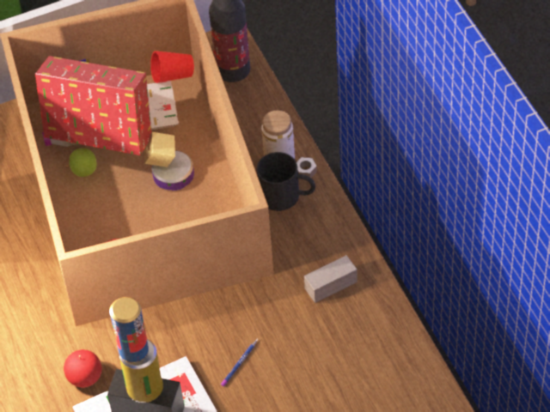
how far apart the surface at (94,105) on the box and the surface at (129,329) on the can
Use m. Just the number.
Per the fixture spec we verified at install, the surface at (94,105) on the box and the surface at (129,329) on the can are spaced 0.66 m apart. 0.66
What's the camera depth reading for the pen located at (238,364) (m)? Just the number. 3.36
